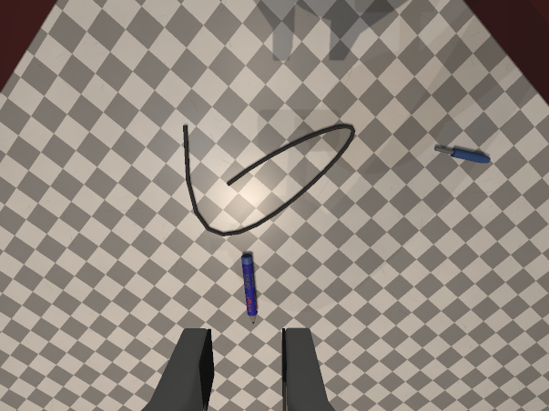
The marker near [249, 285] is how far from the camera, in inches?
The depth is 14.5 inches.

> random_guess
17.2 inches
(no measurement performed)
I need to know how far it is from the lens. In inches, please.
Close to 14.5 inches.

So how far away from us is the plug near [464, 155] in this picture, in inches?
The camera is 12.9 inches from the plug near [464, 155].

